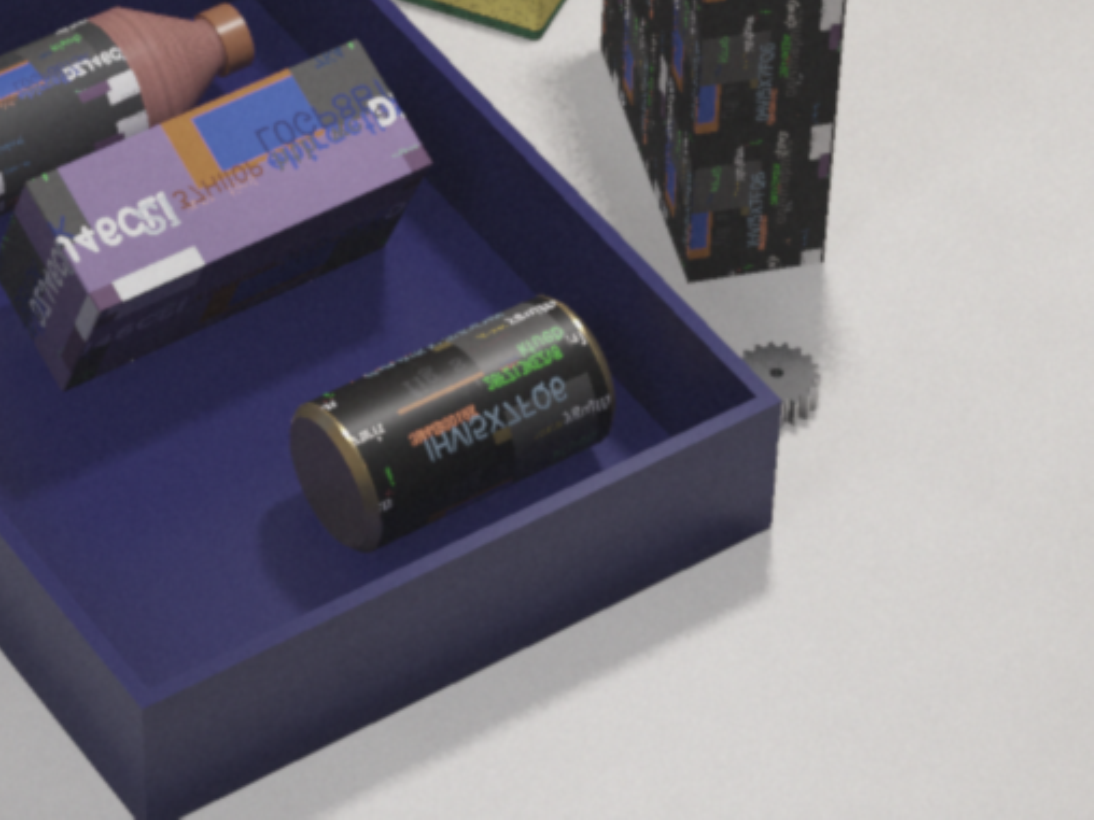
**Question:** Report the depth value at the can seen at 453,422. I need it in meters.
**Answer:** Approximately 2.15 m

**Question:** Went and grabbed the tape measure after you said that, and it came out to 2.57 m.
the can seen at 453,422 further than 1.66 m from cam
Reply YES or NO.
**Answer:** YES

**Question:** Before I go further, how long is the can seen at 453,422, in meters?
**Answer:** Approximately 0.16 m

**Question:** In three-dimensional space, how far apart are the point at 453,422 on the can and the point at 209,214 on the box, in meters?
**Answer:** Approximately 0.17 m

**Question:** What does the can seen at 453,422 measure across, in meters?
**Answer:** Approximately 0.08 m

